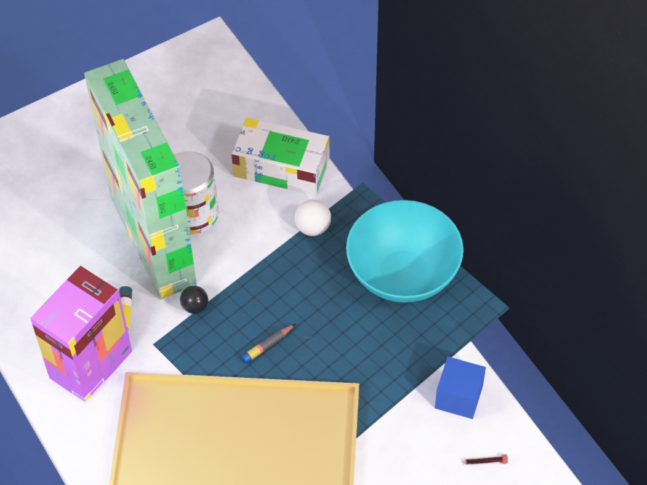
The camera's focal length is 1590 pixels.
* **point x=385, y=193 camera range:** 3.12 m
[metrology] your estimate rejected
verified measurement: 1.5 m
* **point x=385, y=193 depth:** 1.5 m
